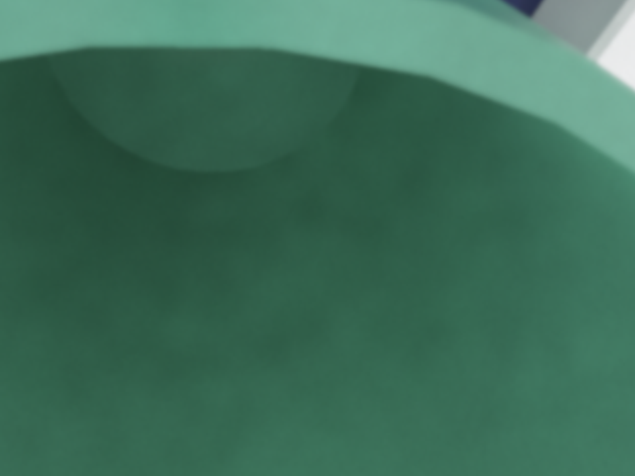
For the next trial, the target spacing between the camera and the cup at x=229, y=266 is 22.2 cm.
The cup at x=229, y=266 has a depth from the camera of 11.8 cm.
